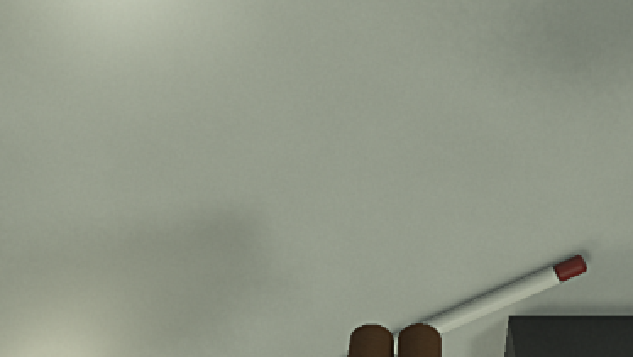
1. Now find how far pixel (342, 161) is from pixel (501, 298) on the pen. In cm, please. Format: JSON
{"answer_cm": 8}
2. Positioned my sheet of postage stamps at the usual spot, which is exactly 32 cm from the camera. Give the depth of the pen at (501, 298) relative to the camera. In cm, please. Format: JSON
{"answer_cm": 27.1}
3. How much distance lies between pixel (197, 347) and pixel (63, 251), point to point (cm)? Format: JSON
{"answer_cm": 6.2}
